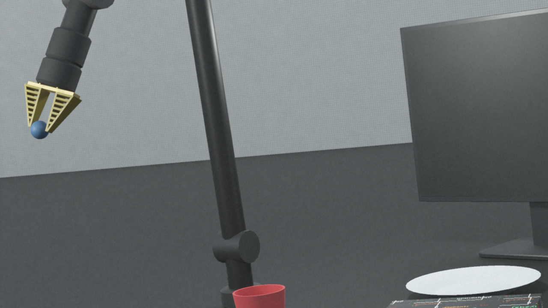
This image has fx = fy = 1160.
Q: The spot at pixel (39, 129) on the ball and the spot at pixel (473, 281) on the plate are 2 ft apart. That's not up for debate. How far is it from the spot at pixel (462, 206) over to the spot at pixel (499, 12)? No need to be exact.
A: 5 ft
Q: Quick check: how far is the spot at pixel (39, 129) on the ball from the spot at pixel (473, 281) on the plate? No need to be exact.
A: 2 ft
